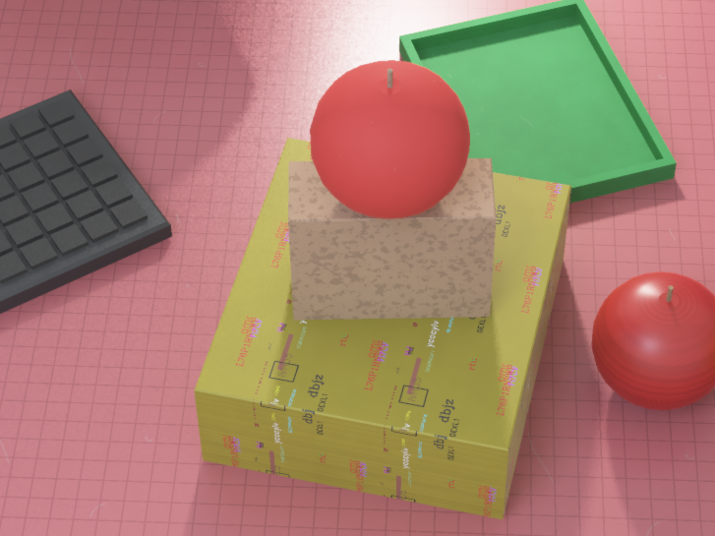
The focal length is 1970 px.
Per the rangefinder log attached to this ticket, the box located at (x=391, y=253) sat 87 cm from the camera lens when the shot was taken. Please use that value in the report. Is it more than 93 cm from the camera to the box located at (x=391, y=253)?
Nope.
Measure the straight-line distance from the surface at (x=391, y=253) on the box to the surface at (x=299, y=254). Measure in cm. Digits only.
4
